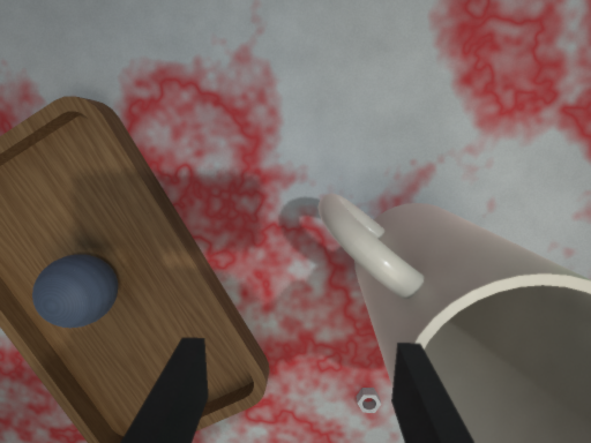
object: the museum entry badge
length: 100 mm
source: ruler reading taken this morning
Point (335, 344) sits 213 mm from the camera.
